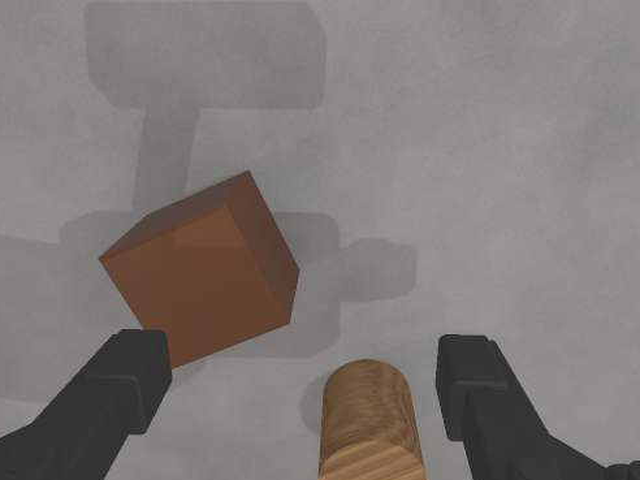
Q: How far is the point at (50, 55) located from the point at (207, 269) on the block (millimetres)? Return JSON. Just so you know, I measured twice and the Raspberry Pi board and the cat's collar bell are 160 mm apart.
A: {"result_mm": 84}
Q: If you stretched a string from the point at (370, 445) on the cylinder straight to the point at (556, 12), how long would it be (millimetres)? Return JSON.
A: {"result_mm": 137}
